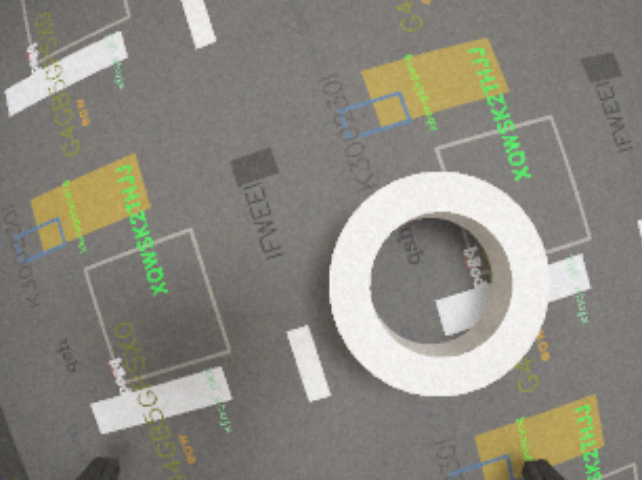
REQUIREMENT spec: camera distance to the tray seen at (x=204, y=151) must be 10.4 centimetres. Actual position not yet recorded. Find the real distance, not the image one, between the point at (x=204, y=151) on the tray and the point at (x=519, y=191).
8.2 centimetres

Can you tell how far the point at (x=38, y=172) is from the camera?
14.5 centimetres

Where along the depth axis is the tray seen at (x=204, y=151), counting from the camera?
14.1 centimetres

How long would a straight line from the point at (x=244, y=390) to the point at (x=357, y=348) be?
3.8 centimetres

